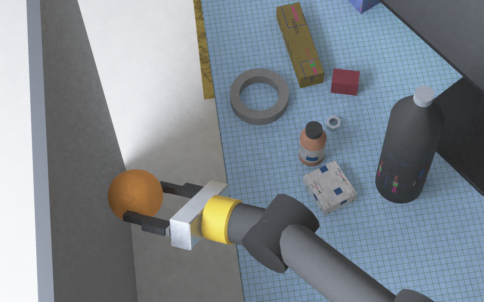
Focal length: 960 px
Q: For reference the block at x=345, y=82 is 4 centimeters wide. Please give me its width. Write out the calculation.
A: Physical span ≈ 4.0 cm (as stated)
Answer: 4.0 cm
